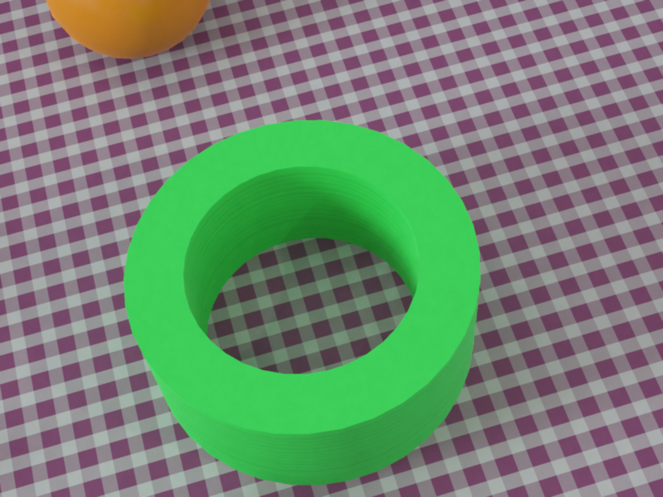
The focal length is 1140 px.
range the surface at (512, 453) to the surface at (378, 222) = 9.1 cm.
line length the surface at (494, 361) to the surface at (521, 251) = 4.5 cm.
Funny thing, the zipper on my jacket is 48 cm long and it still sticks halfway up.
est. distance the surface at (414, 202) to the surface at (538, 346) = 7.1 cm.
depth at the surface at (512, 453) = 38.1 cm.
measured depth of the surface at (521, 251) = 41.9 cm.
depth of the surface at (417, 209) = 37.4 cm.
